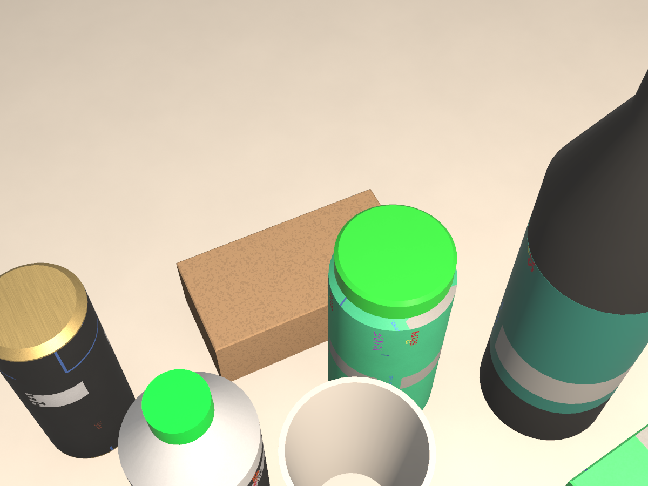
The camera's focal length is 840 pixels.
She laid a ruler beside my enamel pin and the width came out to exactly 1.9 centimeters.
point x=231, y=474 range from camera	38.2 centimeters
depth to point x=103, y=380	43.5 centimeters
